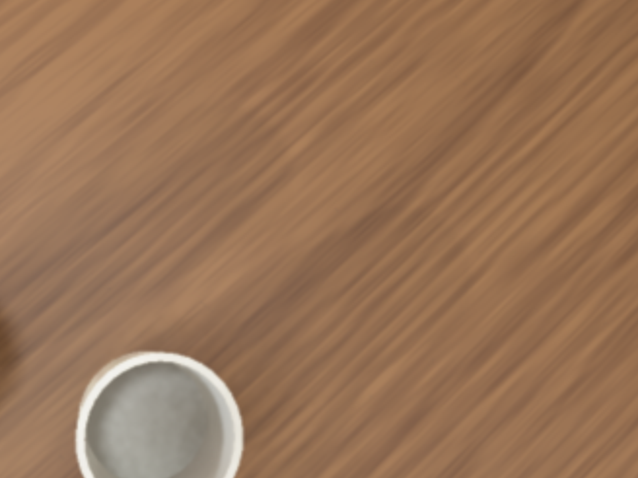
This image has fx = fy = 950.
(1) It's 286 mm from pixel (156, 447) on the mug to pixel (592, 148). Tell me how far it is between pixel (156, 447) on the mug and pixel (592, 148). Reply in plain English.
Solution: Straight-line distance, pixel (156, 447) on the mug to pixel (592, 148): 286 mm.
